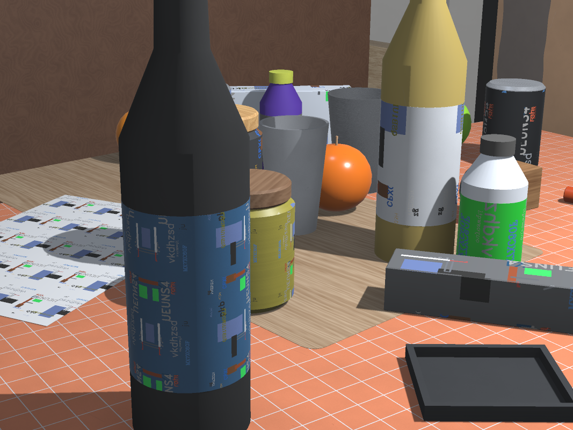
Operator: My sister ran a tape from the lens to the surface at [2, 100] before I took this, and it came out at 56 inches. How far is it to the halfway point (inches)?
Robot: 28 inches
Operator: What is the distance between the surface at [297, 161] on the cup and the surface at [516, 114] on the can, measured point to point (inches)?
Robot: 15.9 inches
